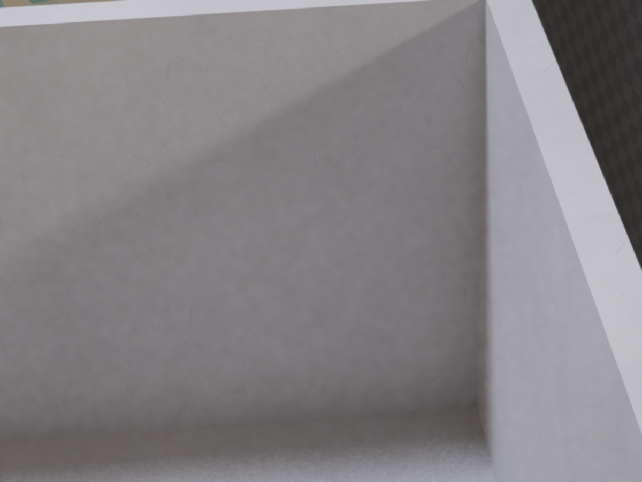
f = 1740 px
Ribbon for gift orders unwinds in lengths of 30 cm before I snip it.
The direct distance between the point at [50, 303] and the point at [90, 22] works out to 11 cm.
